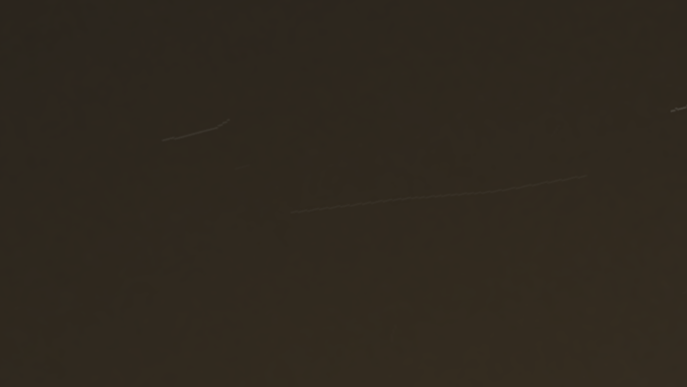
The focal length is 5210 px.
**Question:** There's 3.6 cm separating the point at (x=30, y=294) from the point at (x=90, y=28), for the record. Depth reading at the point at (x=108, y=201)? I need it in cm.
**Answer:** 47.2 cm

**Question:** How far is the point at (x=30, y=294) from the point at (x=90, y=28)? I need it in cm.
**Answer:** 3.6 cm

